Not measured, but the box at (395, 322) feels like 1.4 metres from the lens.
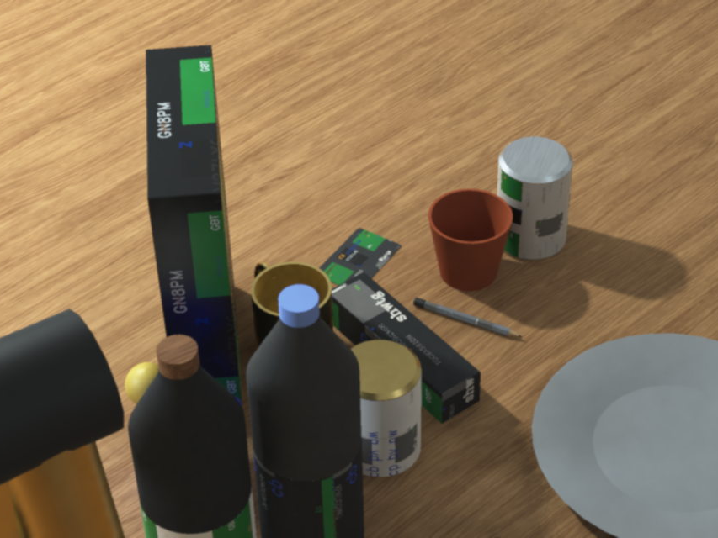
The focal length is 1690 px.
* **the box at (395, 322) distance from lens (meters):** 1.6
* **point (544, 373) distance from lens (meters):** 1.6
